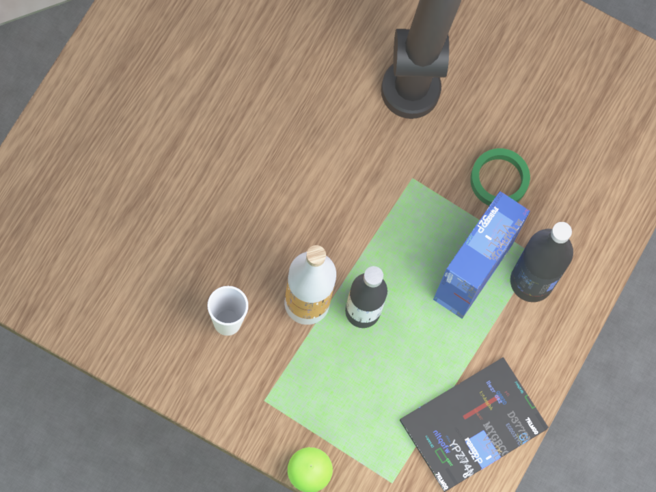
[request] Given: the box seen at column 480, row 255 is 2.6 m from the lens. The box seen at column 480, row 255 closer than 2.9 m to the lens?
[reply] yep
